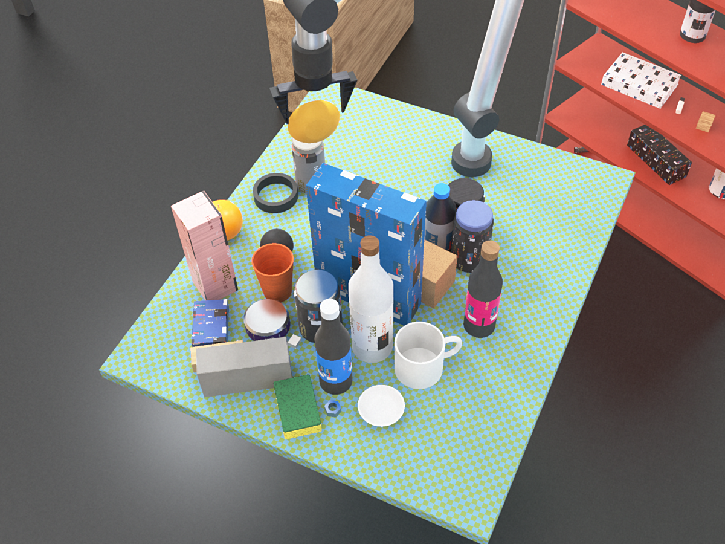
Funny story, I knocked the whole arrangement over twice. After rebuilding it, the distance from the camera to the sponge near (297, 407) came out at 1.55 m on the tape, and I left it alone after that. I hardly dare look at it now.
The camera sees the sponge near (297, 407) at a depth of 1.55 m.
